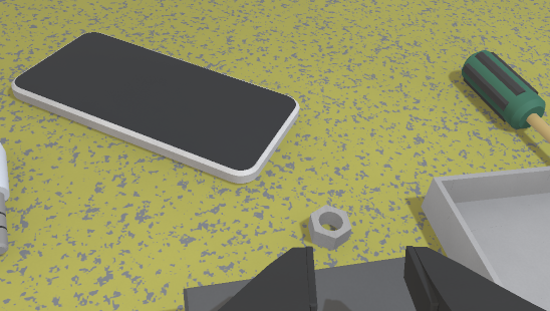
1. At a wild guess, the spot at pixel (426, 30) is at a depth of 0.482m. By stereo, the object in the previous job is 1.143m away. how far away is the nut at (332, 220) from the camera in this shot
That's 0.222m.
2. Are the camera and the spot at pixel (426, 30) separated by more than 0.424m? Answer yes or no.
No.
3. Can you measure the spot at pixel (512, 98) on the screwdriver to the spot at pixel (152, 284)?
~0.211m
